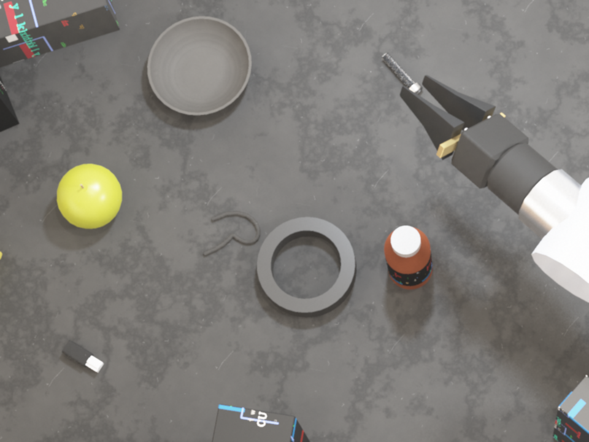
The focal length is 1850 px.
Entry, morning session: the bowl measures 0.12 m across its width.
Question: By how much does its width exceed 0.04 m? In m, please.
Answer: 0.08 m

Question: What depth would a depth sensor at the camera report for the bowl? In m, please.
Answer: around 2.16 m

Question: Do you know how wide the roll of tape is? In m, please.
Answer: around 0.11 m

